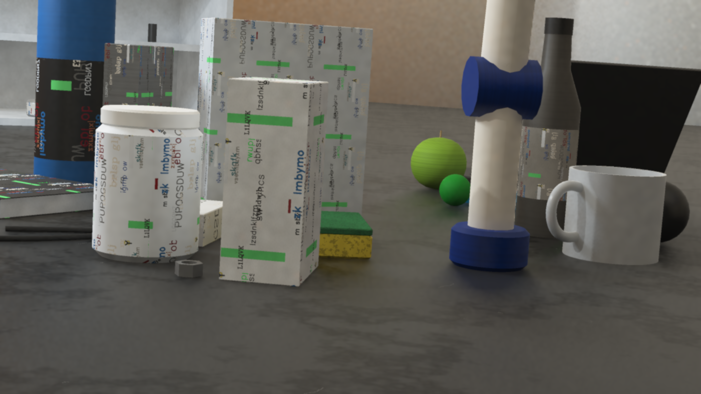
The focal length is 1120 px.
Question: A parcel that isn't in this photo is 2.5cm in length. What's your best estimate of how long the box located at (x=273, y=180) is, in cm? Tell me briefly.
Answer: The true length of the box located at (x=273, y=180), not its pixel size, is 15.6cm.

